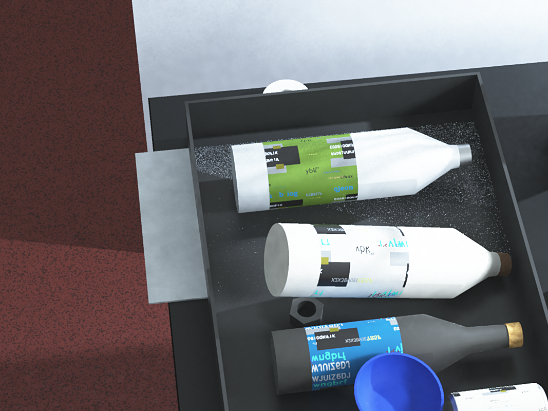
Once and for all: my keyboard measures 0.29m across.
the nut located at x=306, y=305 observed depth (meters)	1.92
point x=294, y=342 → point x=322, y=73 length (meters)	0.85
